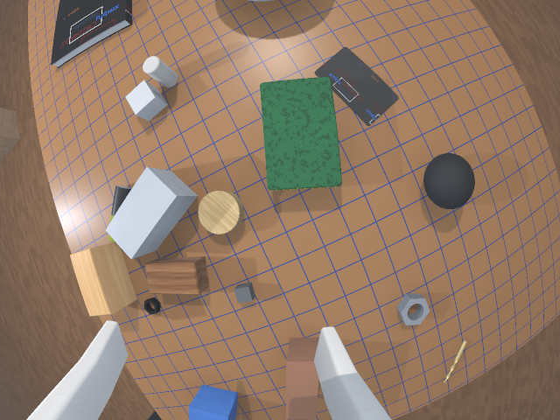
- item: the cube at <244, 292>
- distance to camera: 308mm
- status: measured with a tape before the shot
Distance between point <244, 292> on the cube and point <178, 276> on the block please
79mm.
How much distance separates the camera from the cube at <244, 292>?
308mm.
